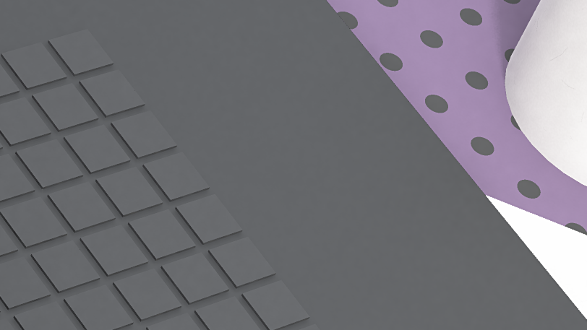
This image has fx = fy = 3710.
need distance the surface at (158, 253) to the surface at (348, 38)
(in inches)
5.3
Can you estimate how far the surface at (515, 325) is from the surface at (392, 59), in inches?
5
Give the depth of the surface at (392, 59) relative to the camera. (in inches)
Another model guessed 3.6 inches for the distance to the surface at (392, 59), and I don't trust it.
50.4
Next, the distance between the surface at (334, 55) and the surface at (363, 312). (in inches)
4.5
